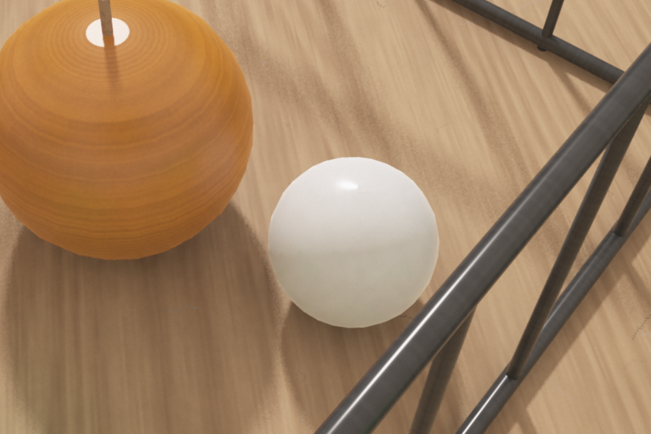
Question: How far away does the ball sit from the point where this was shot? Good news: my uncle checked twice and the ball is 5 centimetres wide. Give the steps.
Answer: Actual size = 5.0 cm (as stated)
Opposite edges: (268, 242), (438, 242)
Size in pixels = 438 - 268 = 170 px
Focal length ≈ 1010 px
Distance from the camera = focal length · actual size / size in pixels = 1010 · 5.0 / 170 = 29.7 cm
